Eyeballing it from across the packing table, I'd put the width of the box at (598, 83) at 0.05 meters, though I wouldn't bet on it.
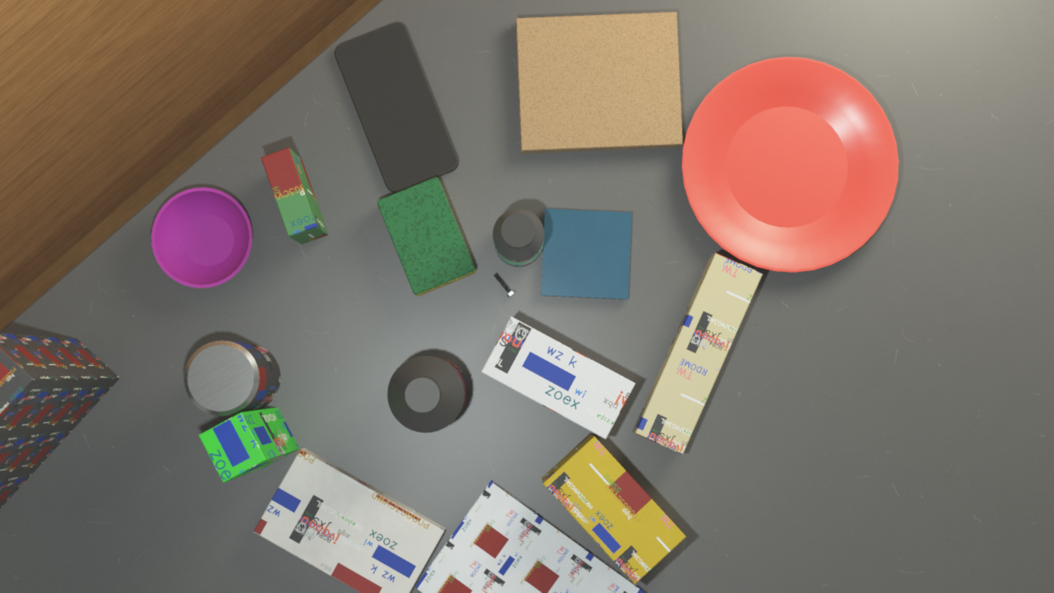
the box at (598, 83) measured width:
0.15 meters.
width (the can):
0.06 meters.
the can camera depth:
1.28 meters.
